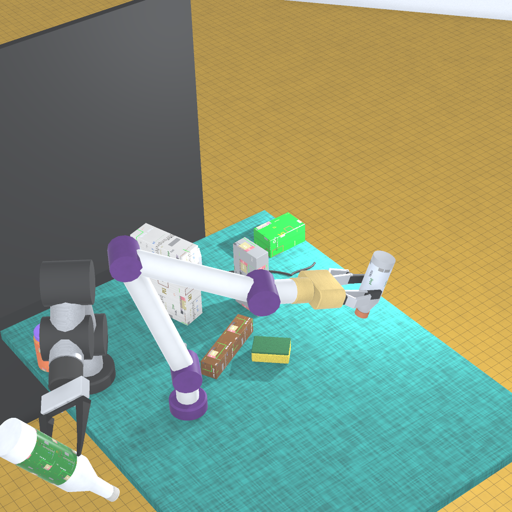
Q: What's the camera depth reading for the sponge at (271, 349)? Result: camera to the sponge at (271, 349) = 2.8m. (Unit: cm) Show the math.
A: Depth = 280.0 cm (given)
So the depth is 280.0 cm.
